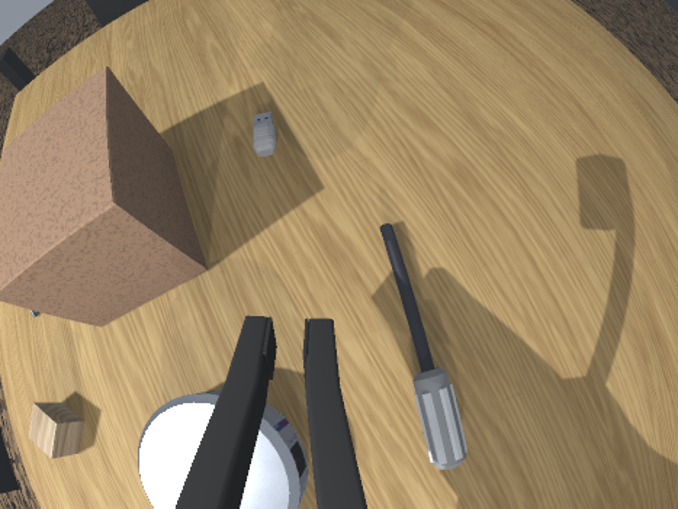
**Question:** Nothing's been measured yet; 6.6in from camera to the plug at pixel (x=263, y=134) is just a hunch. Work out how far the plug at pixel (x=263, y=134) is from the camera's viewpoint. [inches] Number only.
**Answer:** 8.1

